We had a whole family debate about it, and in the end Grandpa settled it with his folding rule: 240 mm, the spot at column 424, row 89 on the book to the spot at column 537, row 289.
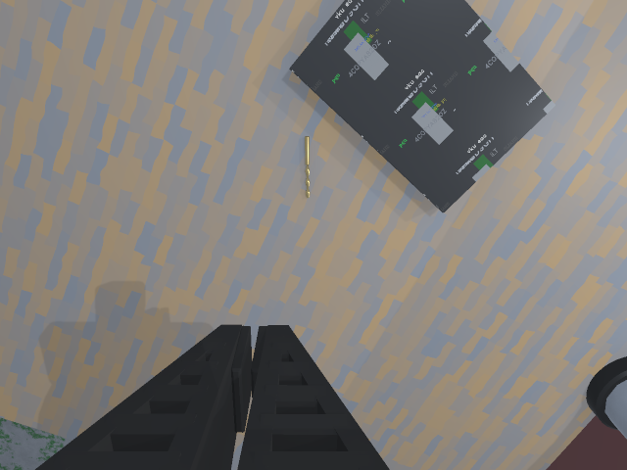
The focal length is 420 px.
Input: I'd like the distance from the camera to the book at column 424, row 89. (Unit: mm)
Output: 342
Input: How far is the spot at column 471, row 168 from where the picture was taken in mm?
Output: 366
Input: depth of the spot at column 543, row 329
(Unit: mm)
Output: 451
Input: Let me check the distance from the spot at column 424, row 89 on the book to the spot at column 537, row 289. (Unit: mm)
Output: 240
